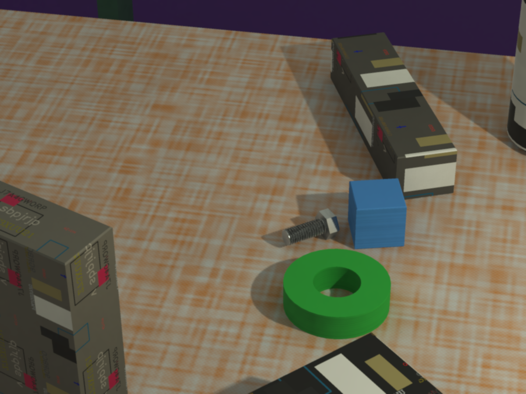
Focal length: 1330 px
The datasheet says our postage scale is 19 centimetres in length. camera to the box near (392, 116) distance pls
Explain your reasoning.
Physical size ≈ 5.9 cm
Edge pixels: (360, 135), (423, 96)
Size in pixels = sqrt((423 - 360)^2 + (135 - 96)^2) = 74 px
Distance from the camera = focal length * physical size / size in pixels = 1330 * 5.9 / 74 = 106.0 cm
